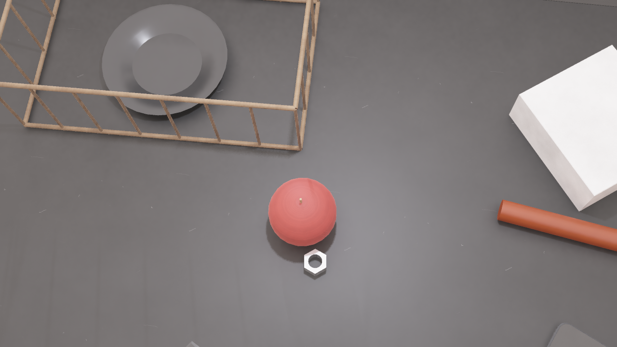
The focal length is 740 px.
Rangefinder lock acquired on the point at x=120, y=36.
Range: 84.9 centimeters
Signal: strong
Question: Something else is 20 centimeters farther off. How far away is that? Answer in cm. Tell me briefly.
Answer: Going by the figure you gave, it's 104.9 centimeters.

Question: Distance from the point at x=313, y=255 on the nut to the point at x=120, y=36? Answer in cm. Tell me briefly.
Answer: 34.1 centimeters

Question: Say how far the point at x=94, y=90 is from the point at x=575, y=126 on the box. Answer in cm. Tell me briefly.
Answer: 48.3 centimeters

